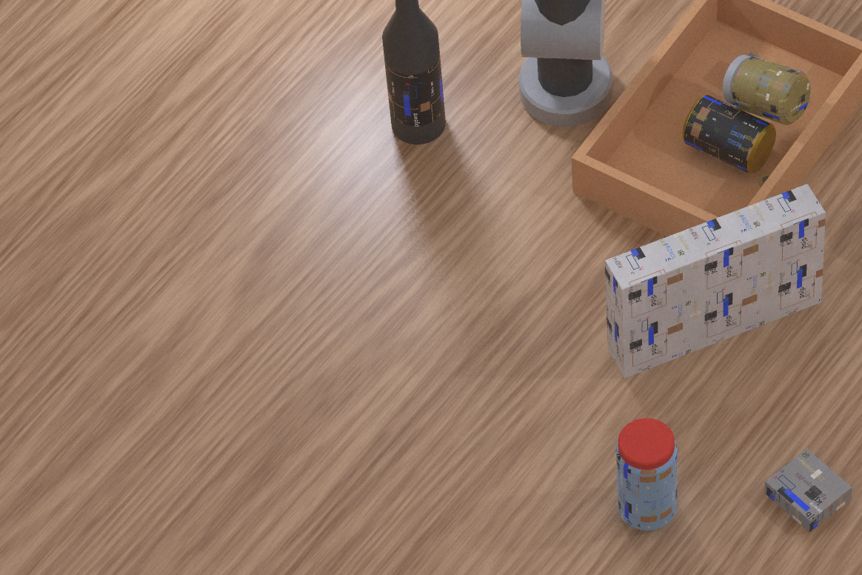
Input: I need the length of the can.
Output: 0.4 feet
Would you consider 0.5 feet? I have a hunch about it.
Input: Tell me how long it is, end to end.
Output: 0.4 feet
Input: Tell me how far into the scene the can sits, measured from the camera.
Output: 16 feet
